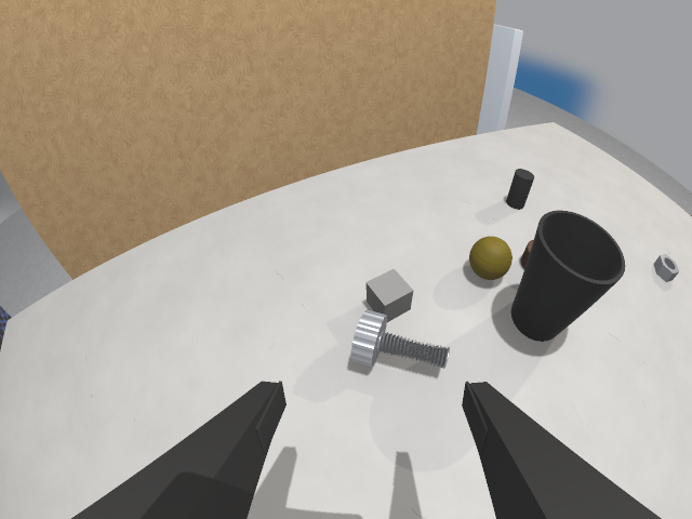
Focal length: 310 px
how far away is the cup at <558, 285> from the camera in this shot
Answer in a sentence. The range from the camera to the cup at <558, 285> is 16 centimeters.
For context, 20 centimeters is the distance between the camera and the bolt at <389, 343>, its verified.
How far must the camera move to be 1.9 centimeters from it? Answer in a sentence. It works out to 18.1 centimeters.
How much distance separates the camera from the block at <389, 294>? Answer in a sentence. The depth of the block at <389, 294> is 22.7 centimeters.
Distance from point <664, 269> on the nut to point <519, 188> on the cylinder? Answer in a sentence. In the real scene, point <519, 188> on the cylinder and point <664, 269> on the nut are separated by 22.4 centimeters, point to point.
